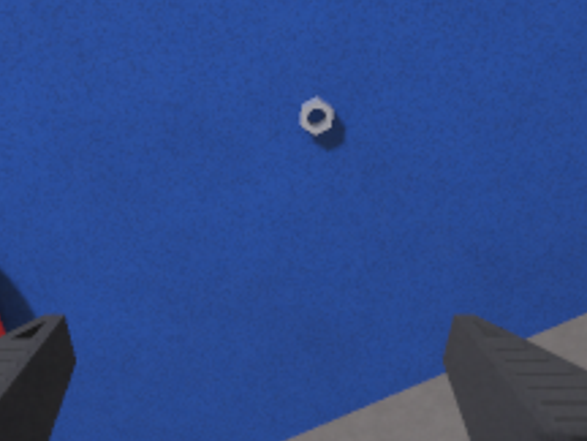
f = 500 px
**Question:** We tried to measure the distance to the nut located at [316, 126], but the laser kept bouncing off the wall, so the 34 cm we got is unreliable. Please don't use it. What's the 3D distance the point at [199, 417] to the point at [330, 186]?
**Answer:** around 21.8 cm

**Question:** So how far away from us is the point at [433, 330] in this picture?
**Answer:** around 34.8 cm

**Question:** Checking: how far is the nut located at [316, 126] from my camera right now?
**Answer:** around 27 cm

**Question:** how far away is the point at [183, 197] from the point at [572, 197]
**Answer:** around 22.8 cm

